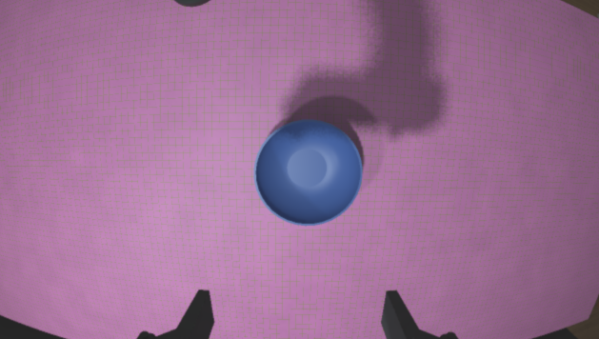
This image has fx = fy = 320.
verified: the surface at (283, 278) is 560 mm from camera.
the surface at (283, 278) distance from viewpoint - 560 mm
